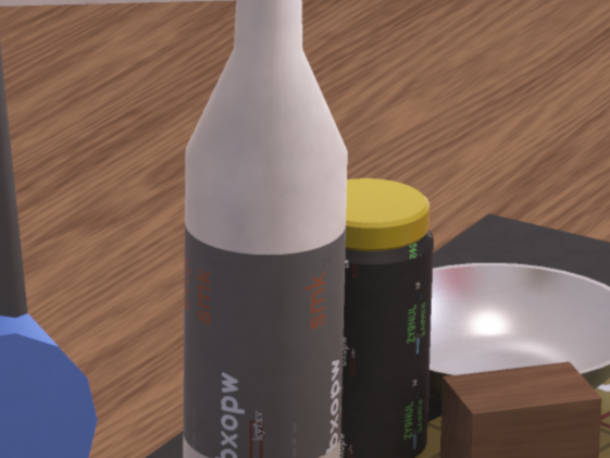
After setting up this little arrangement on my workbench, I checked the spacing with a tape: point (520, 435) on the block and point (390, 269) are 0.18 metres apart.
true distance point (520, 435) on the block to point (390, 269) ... 0.18 metres
